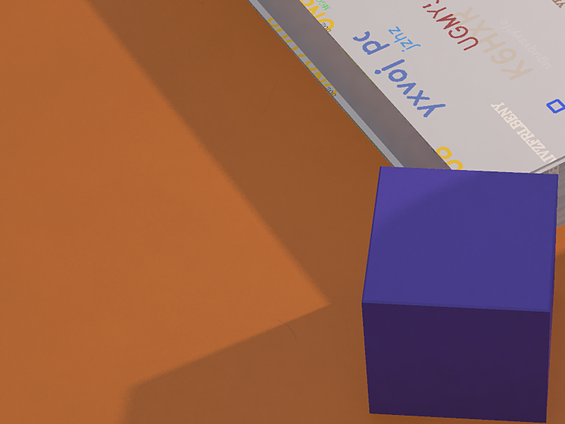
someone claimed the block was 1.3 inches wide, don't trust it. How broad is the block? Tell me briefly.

1.7 inches wide.

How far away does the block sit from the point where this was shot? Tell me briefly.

Close to 18.9 inches.

